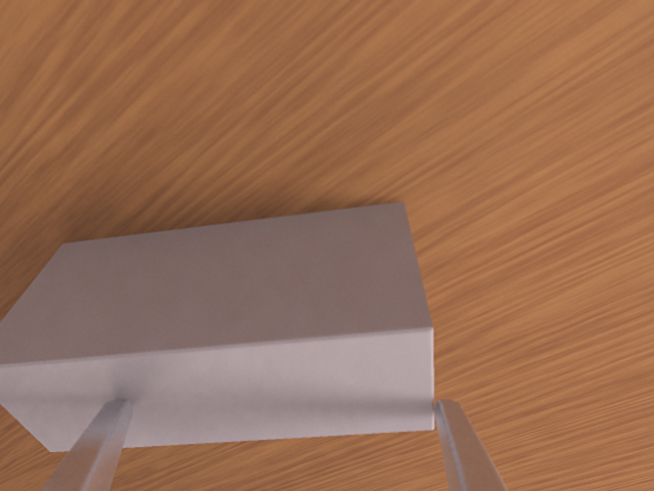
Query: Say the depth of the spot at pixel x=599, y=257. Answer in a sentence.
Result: The spot at pixel x=599, y=257 sits about 0.136 m away.
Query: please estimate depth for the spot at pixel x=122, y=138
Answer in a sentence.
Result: It's about 0.114 m away.
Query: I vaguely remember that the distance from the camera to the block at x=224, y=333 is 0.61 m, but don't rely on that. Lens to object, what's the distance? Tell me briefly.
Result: About 0.094 m.
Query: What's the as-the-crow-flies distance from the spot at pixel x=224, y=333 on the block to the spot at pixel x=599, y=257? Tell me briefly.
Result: Approximately 0.113 m.
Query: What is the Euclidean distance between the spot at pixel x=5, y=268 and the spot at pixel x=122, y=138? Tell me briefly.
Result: Estimated: 0.069 m.
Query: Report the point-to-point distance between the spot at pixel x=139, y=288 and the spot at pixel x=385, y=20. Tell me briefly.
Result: Straight line: 0.086 m.
